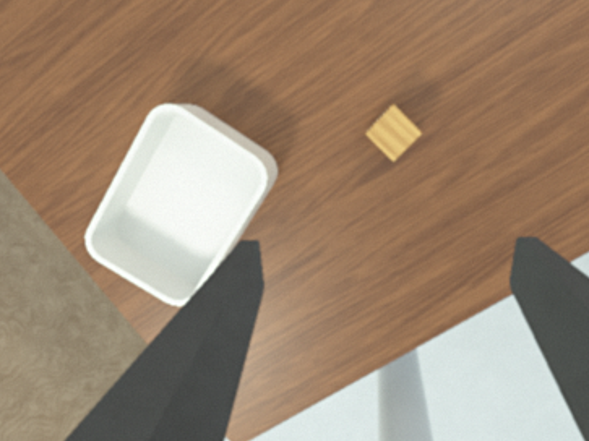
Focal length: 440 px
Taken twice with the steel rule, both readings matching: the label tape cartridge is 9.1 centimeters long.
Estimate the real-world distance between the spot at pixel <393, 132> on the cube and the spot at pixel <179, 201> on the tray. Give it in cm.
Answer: 24 centimeters
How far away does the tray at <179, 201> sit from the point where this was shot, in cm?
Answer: 48.9 centimeters
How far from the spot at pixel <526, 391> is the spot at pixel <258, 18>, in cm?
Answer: 150.5 centimeters
